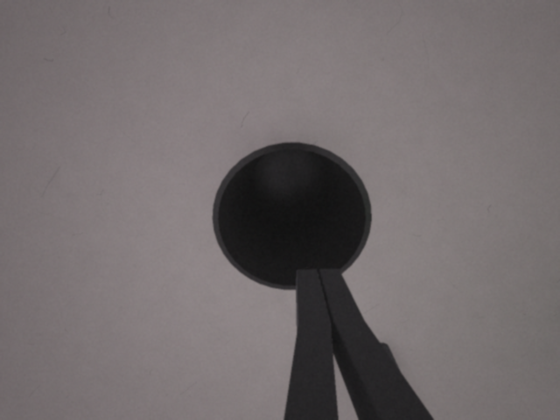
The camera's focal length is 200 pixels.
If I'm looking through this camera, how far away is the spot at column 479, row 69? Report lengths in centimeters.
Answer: 16.1 cm
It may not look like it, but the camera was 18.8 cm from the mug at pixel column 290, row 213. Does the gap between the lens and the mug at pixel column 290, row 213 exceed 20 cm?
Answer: no
